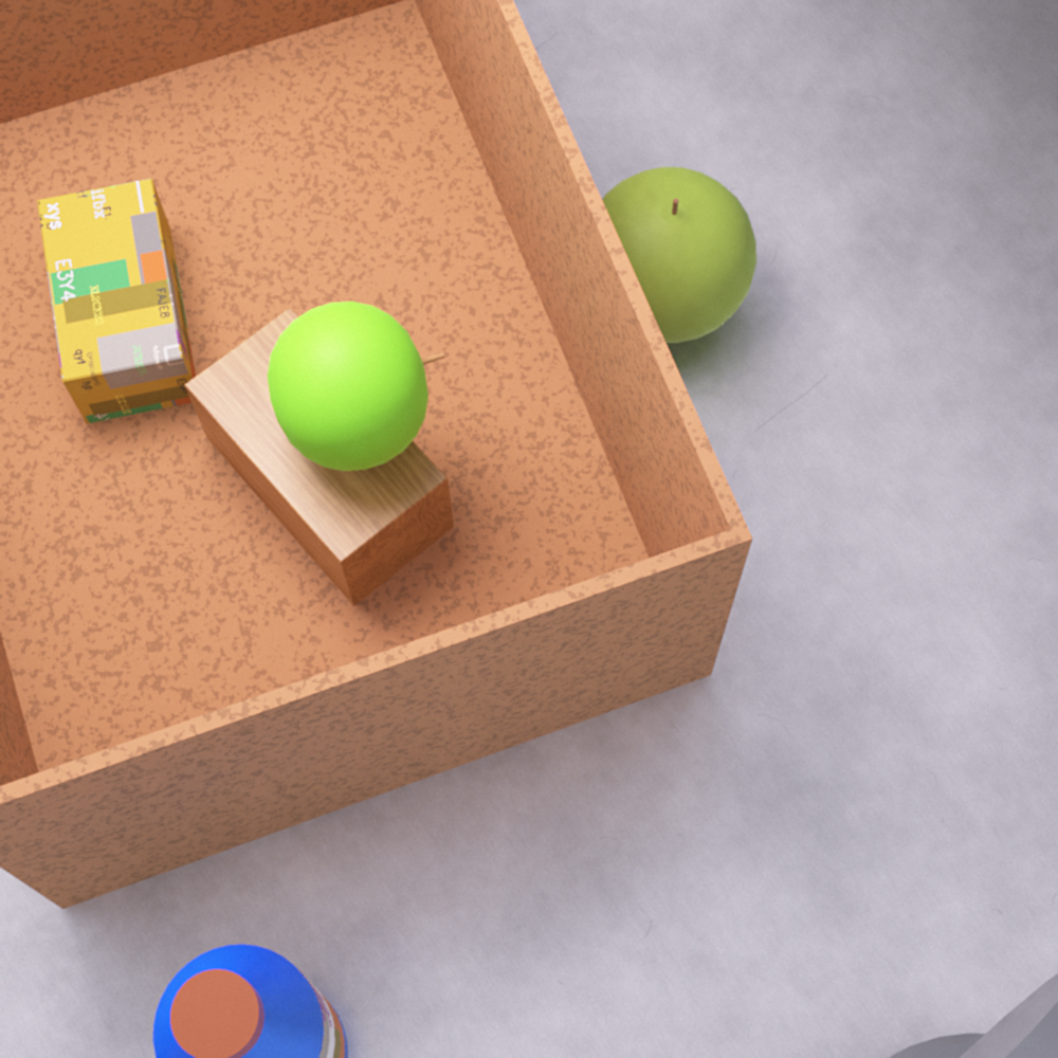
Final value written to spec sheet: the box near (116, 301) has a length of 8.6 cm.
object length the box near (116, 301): 8.6 cm
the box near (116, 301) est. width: 4.7 cm
